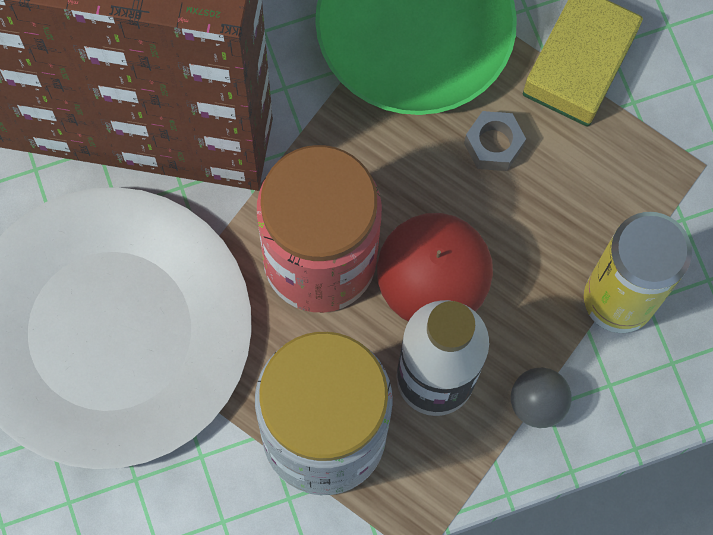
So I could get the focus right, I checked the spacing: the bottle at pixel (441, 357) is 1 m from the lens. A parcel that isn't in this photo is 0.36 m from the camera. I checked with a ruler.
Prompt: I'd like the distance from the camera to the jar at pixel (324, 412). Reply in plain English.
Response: The camera is 0.978 m from the jar at pixel (324, 412).

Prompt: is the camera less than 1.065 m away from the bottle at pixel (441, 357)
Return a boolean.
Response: True

